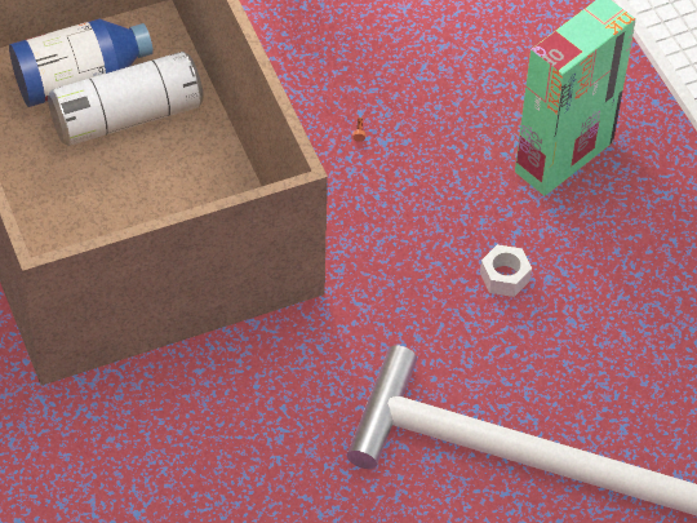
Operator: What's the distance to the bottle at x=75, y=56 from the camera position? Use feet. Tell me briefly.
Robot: Close to 7 feet.
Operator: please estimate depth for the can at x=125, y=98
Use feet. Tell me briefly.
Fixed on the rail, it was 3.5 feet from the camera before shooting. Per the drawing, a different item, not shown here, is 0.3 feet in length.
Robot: 3.5 feet, as you mentioned.
